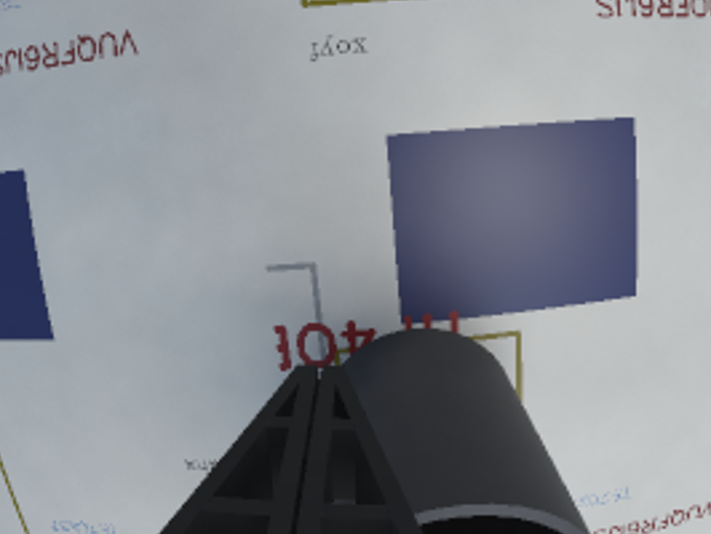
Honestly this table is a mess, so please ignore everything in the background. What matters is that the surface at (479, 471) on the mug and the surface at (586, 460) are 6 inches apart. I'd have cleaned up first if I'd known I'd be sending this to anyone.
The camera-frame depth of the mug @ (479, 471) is 6 inches.
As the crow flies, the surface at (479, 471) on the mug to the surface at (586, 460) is 6 inches.
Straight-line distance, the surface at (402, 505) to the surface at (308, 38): 7 inches.
